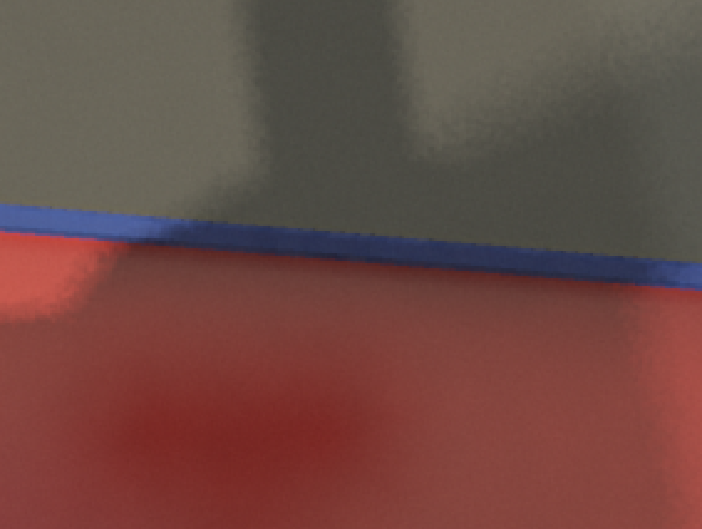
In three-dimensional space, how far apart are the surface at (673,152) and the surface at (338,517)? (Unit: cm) 5.2 cm
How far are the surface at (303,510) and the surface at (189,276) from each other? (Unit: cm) 2.7 cm
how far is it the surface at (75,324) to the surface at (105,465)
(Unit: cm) 1.5 cm
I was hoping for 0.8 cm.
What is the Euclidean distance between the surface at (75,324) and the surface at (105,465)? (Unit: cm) 1.5 cm
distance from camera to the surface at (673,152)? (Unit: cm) 13.5 cm
